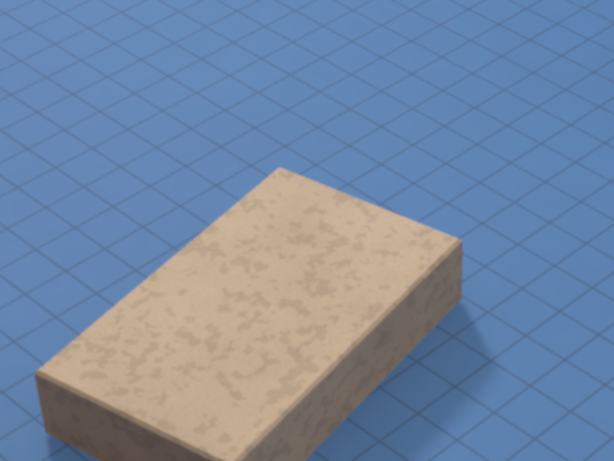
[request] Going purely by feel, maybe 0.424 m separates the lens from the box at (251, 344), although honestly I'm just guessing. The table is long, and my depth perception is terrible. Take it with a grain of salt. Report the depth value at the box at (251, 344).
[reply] 0.422 m
